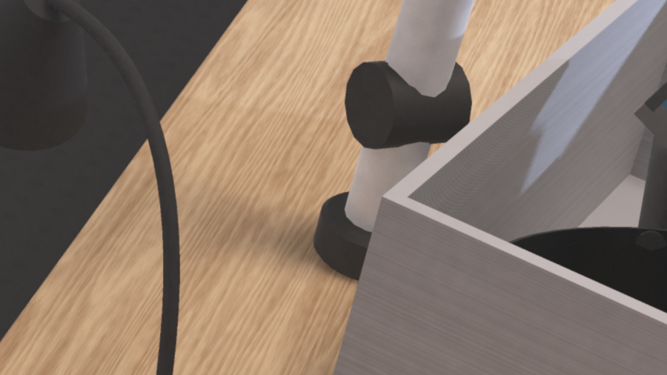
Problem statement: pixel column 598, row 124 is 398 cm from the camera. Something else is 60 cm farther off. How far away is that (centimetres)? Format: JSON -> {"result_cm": 458}
